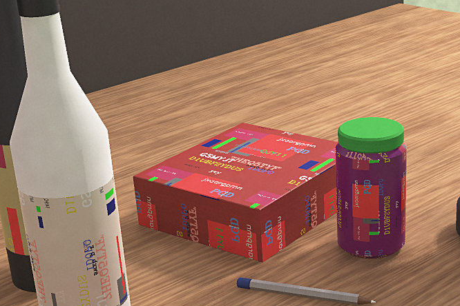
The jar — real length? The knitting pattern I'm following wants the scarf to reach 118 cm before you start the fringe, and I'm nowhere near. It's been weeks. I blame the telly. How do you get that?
Distance ~ 90.7 cm
Opposite edges: (371, 117), (371, 258)
Size in the image = 258 - 117 = 141 px
Focal length ~ 940 px
True size = distance * size in the image / focal length = 90.7 * 141 / 940 = 13.6 cm
